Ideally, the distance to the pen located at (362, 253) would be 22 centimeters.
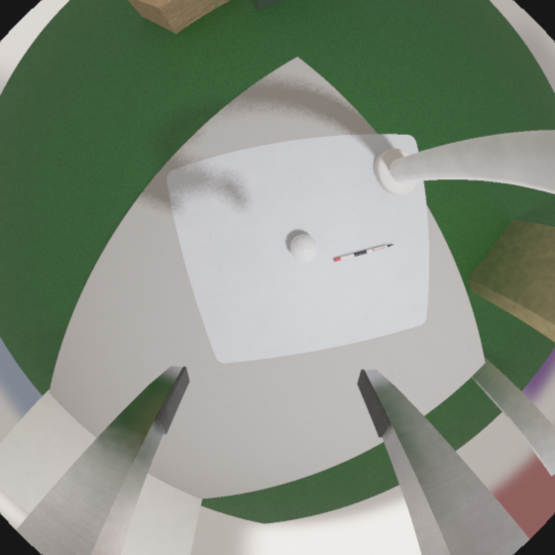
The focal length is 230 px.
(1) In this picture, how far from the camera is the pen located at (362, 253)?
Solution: 39.7 centimeters.
